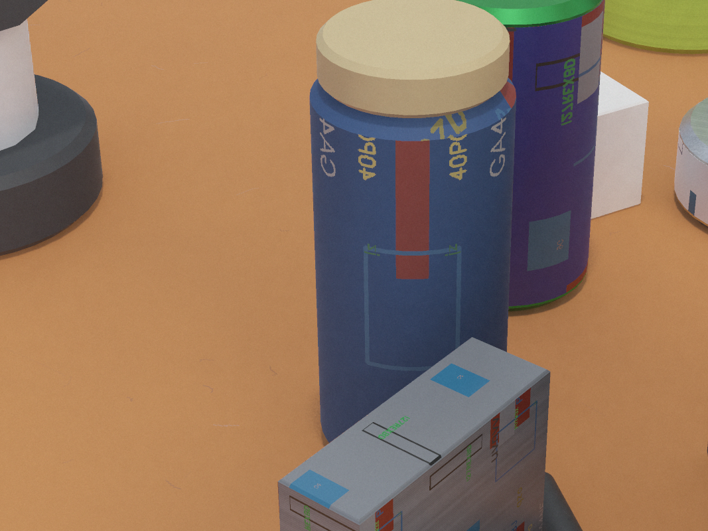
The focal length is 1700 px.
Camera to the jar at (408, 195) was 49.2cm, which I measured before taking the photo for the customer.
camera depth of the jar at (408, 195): 49.2cm
